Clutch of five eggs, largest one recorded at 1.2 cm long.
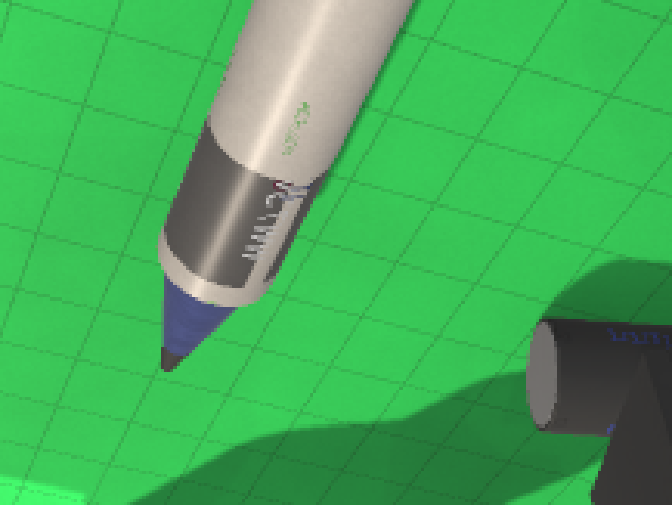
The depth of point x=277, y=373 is 22.3 cm.
